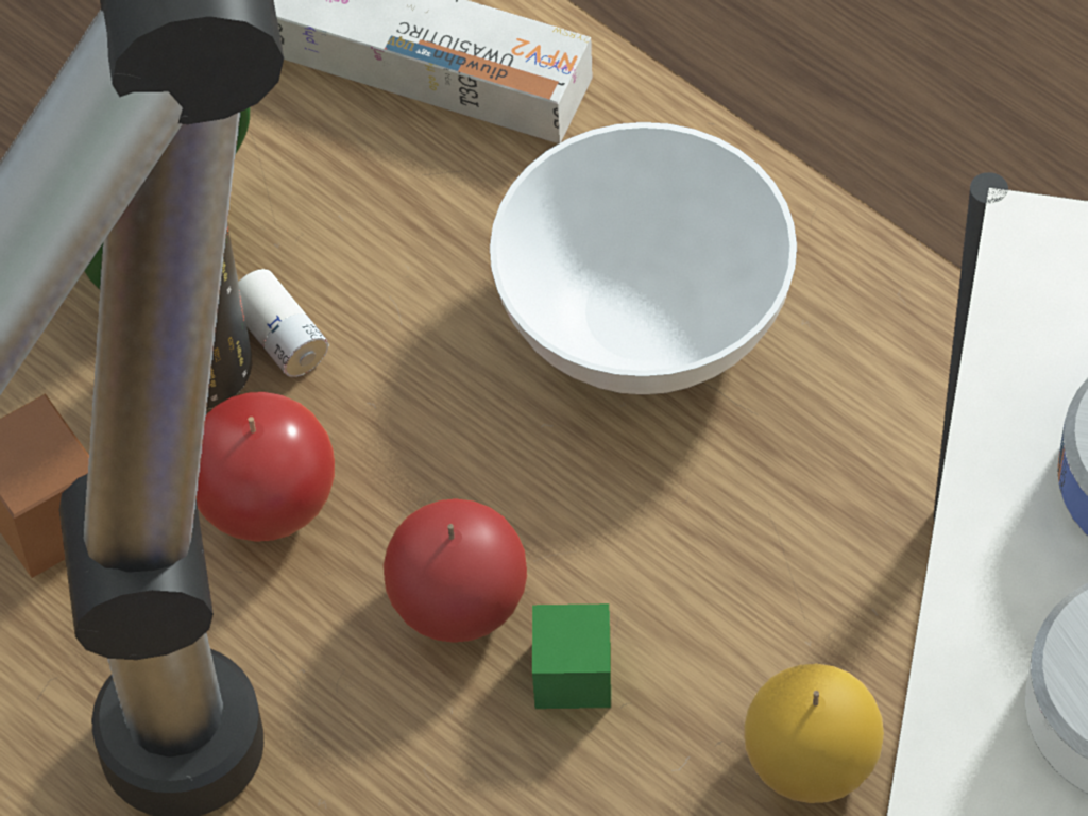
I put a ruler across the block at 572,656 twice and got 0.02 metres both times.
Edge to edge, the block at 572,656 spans 0.02 metres.
